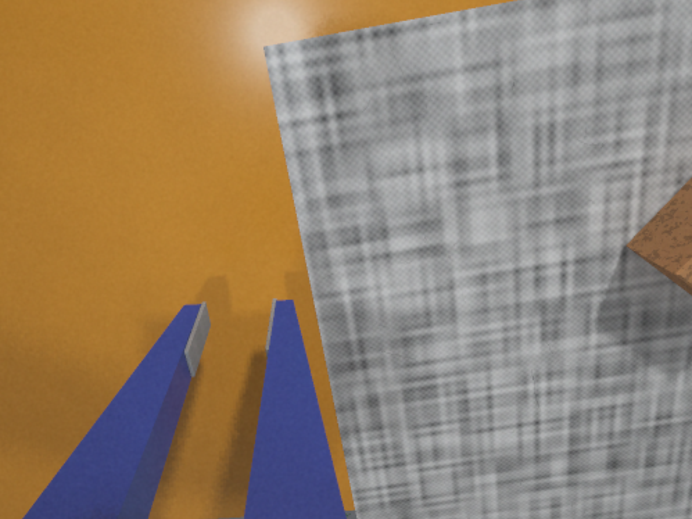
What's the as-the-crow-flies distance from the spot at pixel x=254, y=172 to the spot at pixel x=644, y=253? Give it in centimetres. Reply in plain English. roughly 15.7 centimeters
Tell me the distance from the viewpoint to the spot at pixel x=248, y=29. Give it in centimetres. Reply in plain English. Estimated at 15.3 centimeters.
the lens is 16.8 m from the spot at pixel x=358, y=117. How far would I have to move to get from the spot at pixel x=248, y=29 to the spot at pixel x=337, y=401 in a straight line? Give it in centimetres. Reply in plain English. My estimate is 16.5 centimeters.
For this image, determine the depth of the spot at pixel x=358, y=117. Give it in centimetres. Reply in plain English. That 16.8 m doesn't fit this picture. I'd estimate 16.8 centimeters.
